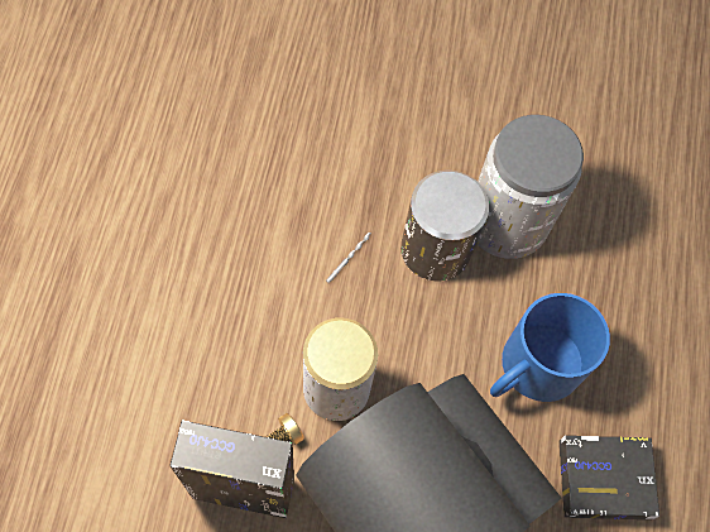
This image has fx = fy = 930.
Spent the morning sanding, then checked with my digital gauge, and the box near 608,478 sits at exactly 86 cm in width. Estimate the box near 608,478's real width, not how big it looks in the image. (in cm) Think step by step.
86 cm can't be right, so I'll go by the picture.
Depth ~ 87.4 cm
Endpoints: (561, 478), (655, 478)
Apparent size = 655 - 561 = 94 px
Actual size = depth * apparent size / focal length = 87.4 * 94 / 930 = 8.8 cm
